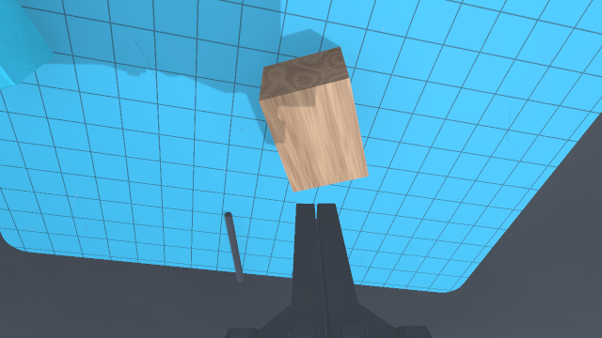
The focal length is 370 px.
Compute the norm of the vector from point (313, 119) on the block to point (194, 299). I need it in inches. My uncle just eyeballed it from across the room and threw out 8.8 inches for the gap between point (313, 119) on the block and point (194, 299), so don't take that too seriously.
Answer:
8.2 inches.
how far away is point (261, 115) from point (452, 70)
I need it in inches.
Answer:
3.7 inches.
